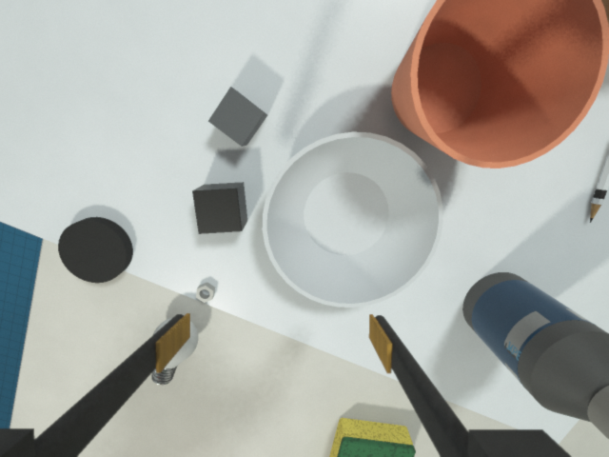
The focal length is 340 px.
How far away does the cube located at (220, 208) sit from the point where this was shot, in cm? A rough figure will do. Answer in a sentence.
The cube located at (220, 208) is at a depth of 22 centimetres.
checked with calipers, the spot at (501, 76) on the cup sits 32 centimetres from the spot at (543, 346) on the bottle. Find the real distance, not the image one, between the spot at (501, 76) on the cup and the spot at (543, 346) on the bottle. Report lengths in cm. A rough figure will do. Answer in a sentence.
From the spot at (501, 76) on the cup to the spot at (543, 346) on the bottle it is 32 centimetres.
